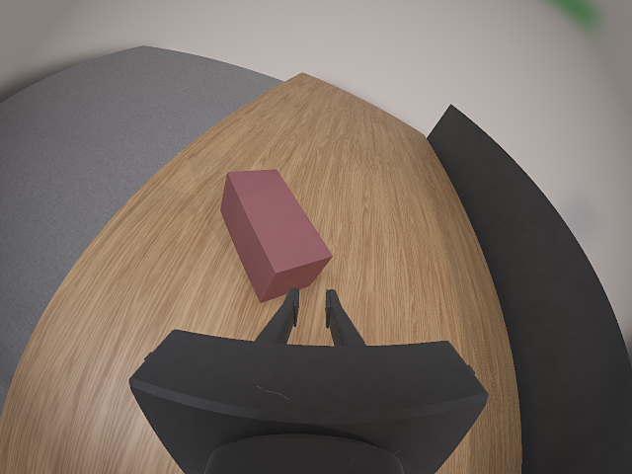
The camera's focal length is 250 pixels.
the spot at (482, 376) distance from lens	27 centimetres
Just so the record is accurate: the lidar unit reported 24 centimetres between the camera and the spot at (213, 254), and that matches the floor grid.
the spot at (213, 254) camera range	24 centimetres
